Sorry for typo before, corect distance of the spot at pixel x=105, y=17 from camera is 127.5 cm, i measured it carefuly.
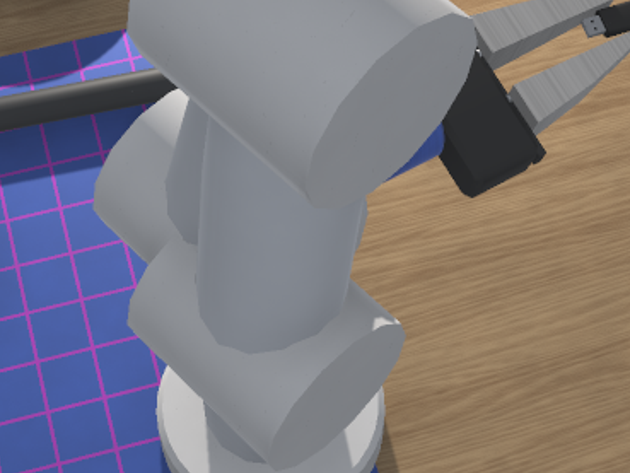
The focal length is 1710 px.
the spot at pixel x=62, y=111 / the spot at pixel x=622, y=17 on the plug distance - 39.8 cm
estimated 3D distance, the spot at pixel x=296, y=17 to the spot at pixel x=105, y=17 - 57.1 cm
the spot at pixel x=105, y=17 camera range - 127.5 cm
